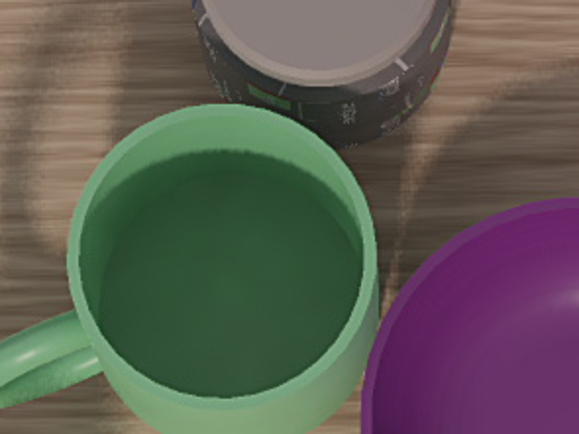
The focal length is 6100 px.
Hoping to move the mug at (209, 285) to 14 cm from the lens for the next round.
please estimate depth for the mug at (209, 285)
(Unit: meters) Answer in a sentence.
The mug at (209, 285) has a depth from the camera of 1.63 metres.
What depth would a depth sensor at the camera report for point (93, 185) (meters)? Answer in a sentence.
The distance between the lens and point (93, 185) is 1.54 metres.
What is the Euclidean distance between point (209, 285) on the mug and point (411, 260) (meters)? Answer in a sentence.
The direct distance between point (209, 285) on the mug and point (411, 260) works out to 0.05 metres.
